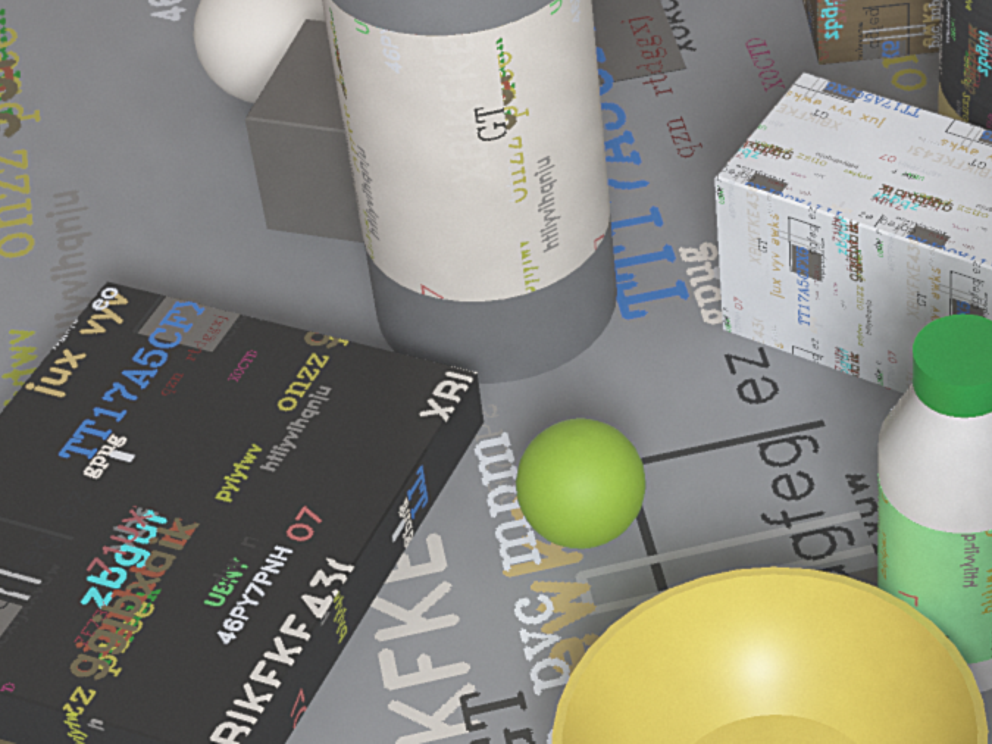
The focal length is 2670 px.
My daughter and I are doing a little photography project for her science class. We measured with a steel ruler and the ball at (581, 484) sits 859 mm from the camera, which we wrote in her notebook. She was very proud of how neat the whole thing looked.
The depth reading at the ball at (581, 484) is 859 mm.
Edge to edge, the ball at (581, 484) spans 41 mm.
